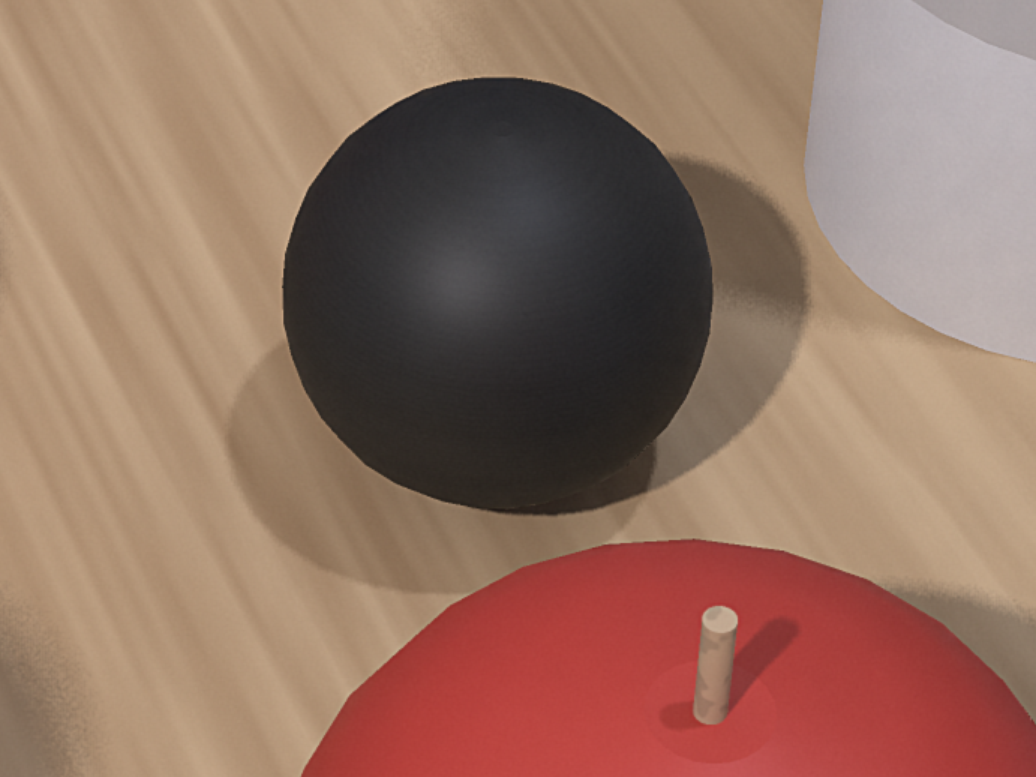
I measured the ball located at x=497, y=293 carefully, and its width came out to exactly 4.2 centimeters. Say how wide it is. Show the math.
Real size ≈ 4.2 cm (as stated)
No estimate is needed, so the answer is 4.2 cm.
